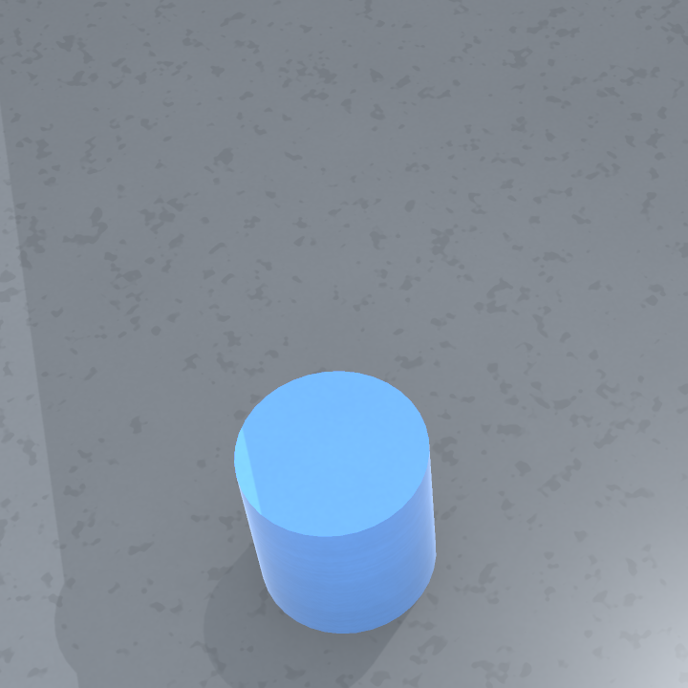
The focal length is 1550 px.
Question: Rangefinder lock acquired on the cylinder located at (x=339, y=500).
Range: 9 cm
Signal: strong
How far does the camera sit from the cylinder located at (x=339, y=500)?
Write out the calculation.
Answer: Distance ≈ 9.0 cm, as given
Answer: 9.0 cm
